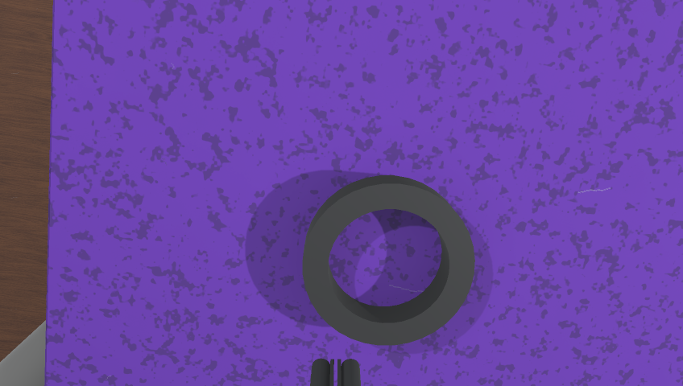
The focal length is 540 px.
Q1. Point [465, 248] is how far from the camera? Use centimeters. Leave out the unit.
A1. 33.5

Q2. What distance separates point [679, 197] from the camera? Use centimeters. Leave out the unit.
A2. 35.6

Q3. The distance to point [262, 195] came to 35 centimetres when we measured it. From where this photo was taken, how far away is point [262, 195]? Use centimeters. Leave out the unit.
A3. 35

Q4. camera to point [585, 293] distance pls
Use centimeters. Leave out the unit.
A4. 37.2

